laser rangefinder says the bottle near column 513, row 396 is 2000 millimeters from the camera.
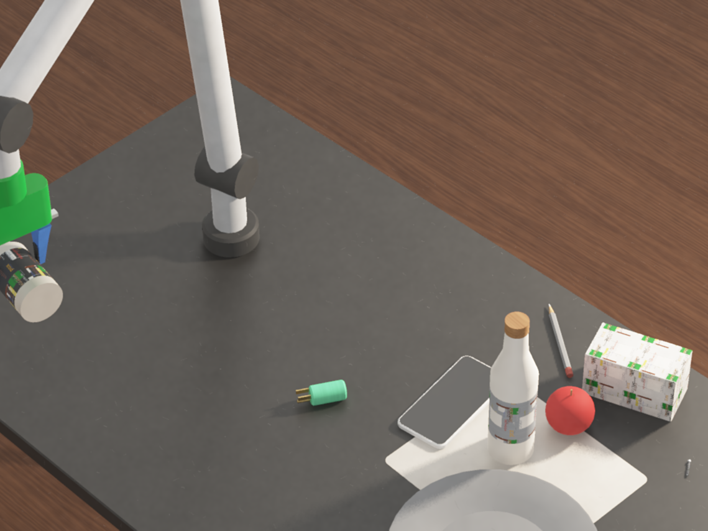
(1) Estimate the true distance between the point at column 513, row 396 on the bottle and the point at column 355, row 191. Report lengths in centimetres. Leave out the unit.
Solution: 42
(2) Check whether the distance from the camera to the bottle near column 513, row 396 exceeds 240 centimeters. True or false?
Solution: False
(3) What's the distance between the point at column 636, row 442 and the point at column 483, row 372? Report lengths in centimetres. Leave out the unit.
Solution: 16
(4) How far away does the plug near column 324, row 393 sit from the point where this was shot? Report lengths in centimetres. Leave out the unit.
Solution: 211
